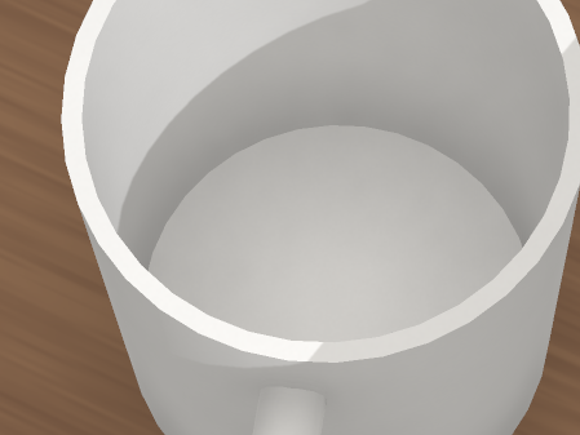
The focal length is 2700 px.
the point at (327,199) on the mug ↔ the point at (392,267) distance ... 18 mm.
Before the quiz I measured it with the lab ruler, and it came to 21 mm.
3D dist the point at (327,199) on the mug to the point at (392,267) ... 21 mm.
